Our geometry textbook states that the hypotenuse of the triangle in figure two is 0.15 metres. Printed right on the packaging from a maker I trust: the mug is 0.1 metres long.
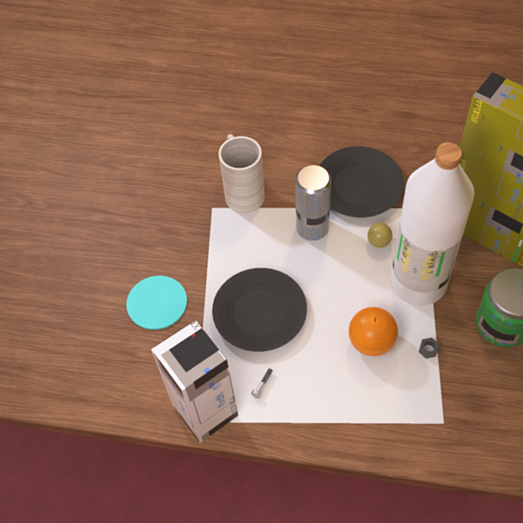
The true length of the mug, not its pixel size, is 0.1 metres.
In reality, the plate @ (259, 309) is 0.12 metres wide.
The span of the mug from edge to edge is 0.05 metres.
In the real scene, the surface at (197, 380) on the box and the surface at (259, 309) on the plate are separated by 0.22 metres, point to point.
